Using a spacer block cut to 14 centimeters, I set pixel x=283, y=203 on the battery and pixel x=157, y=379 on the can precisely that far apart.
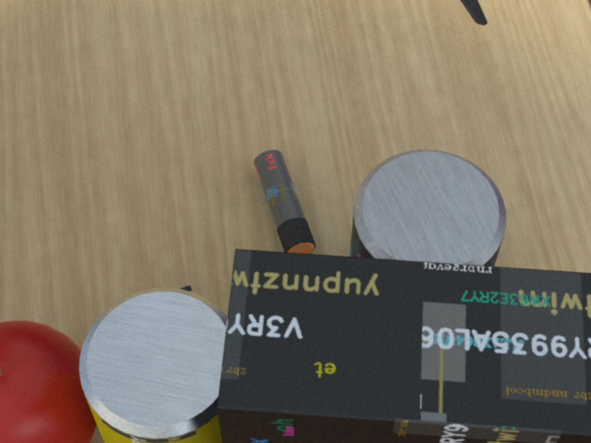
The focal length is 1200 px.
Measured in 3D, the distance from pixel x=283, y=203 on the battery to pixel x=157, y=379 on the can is 14 centimeters.
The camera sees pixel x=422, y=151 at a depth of 46 centimeters.
